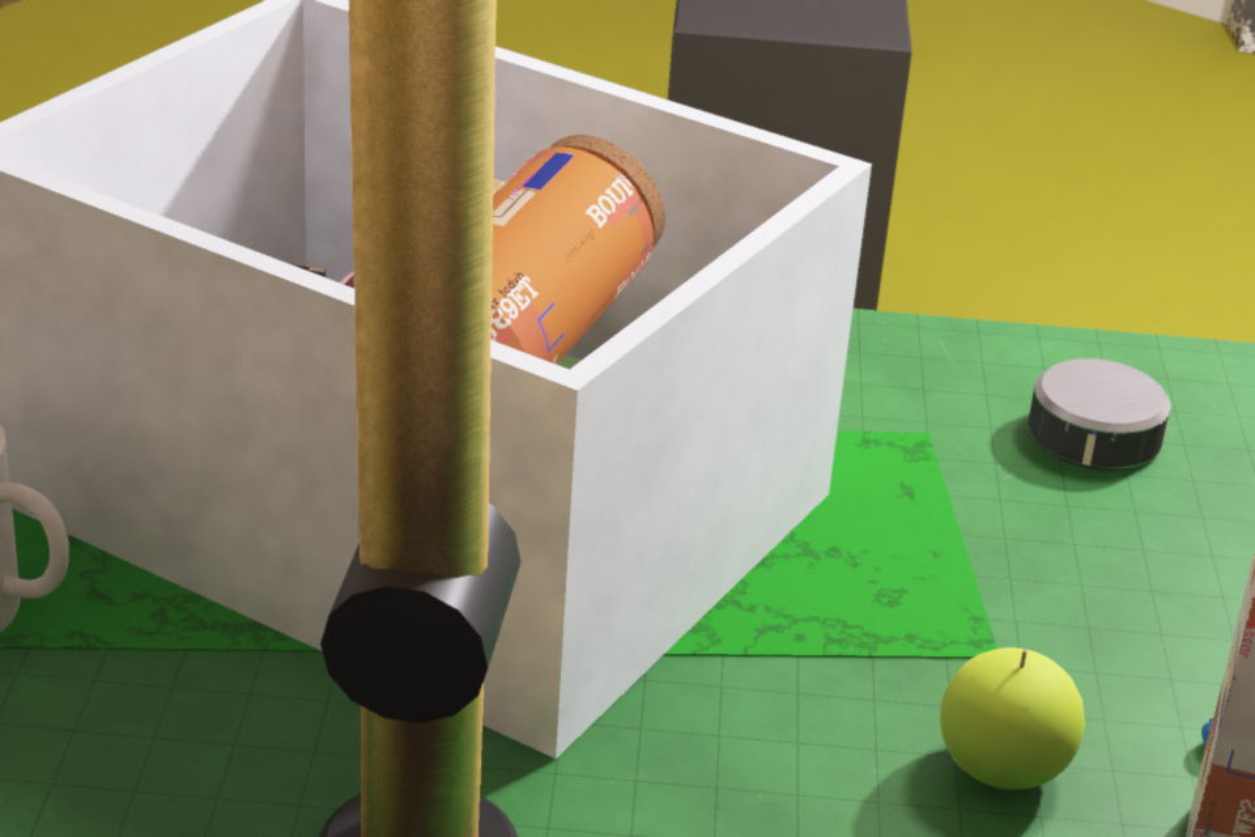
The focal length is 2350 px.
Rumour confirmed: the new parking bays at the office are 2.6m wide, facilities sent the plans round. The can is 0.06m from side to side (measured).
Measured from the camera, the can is 1.04m away.
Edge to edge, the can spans 0.06m.
